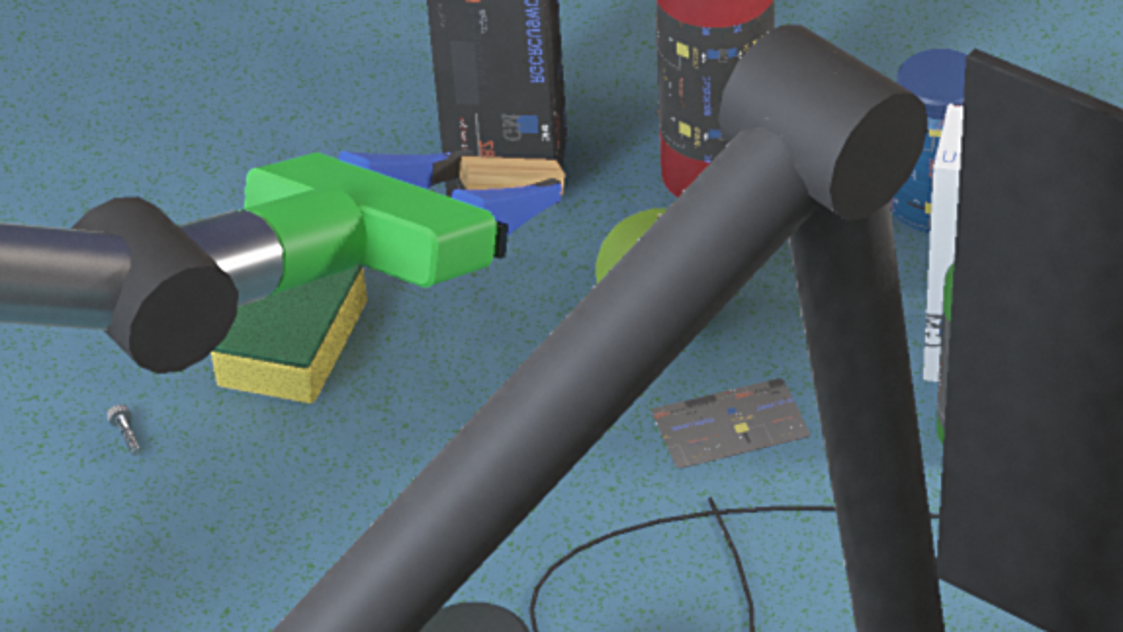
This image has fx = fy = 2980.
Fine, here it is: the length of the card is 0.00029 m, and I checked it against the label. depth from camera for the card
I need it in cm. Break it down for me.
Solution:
0.00029 m can't be right, so I'll go by the picture.
Actual span ≈ 8.4 cm
Edges: (664, 439), (795, 406)
Span in pixels = sqrt((795 - 664)^2 + (439 - 406)^2) = 135 px
Distance from the camera = focal length * actual span / span in pixels = 2980 * 8.4 / 135 = 185.4 cm
